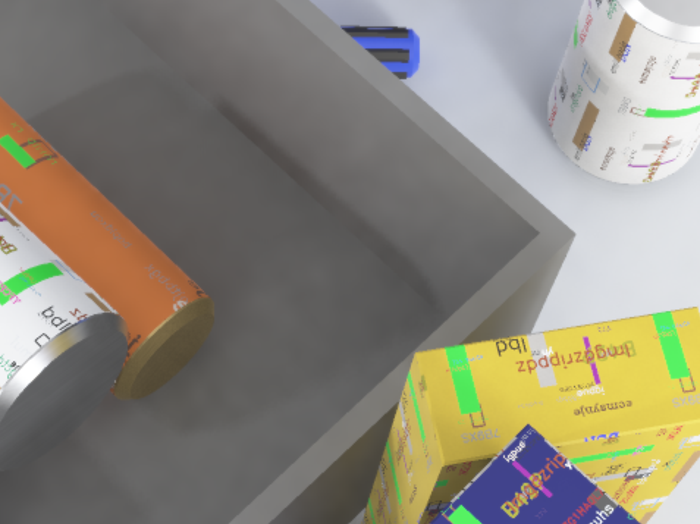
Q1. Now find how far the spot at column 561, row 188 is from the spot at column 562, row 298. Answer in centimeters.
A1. Approximately 5.1 cm.

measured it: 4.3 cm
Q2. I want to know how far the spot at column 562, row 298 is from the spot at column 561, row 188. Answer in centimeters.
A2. The answer is 4.3 cm.

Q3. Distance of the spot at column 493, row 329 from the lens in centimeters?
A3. It's 55.9 cm away.

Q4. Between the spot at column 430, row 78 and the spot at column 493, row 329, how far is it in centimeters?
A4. Straight line: 15.5 cm.

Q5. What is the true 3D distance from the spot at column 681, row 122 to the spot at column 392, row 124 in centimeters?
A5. I get 11.4 cm.

